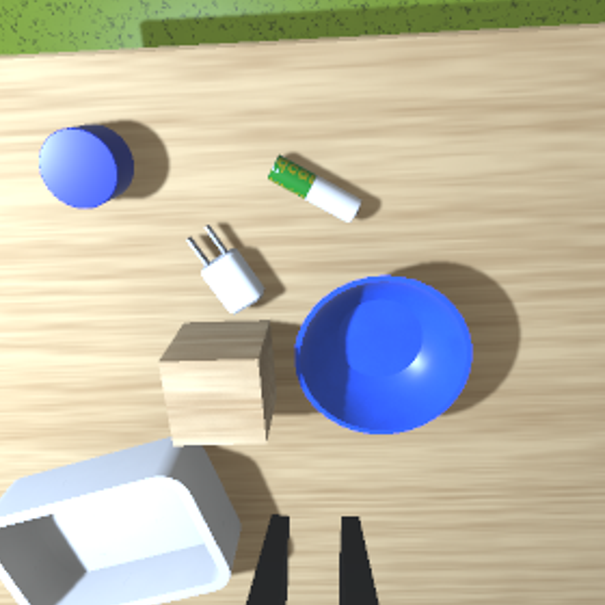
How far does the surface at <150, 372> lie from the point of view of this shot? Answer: Around 36.8 centimetres.
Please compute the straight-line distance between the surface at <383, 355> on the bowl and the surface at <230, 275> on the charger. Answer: Around 10.4 centimetres.
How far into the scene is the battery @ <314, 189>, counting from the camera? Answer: Around 30.6 centimetres.
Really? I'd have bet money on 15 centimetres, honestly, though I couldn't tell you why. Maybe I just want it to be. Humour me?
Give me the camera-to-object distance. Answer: Around 30.6 centimetres.
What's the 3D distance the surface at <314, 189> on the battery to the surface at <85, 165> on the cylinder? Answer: Around 11.6 centimetres.
